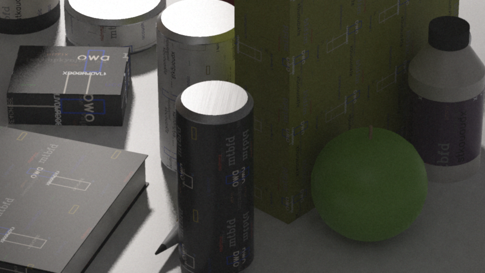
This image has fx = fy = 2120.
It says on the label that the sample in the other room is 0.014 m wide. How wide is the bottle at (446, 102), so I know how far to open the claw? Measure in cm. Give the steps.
Distance from the camera ≈ 156.1 cm
Edges: (407, 97), (483, 101)
Size in the image = √((483 - 407)² + (101 - 97)²) = 76 px
Real size = distance from the camera × size in the image / focal length = 156.1 × 76 / 2120 = 5.6 cm
